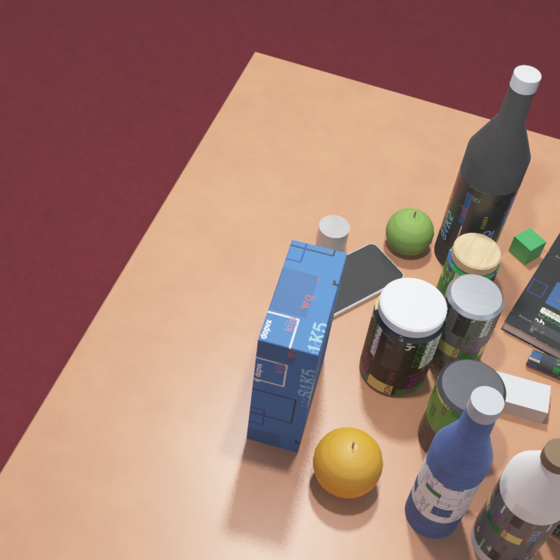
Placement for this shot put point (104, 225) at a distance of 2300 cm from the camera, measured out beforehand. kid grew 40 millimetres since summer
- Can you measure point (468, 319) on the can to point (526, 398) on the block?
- 132 millimetres.
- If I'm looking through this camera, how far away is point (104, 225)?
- I think there's been a mix-up: it looks like 2257 millimetres, not 2300 cm.
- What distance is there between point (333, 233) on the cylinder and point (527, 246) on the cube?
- 258 millimetres.
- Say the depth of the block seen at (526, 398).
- 1076 millimetres.
